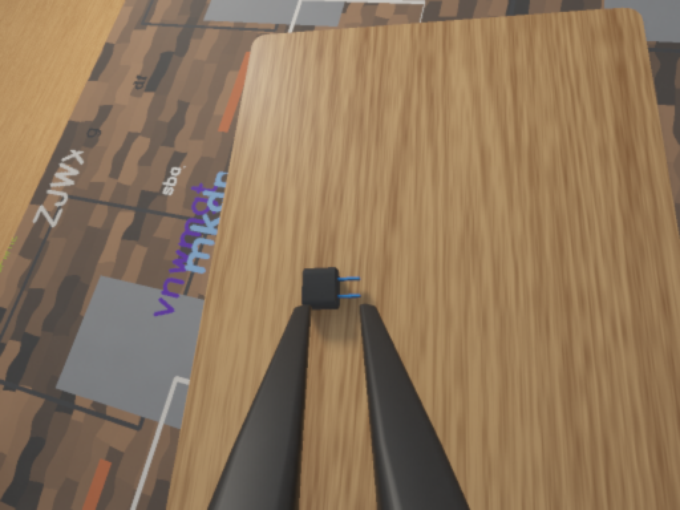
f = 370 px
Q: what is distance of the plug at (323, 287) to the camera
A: Around 26.1 cm
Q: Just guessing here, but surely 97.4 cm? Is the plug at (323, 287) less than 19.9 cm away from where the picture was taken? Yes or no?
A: No
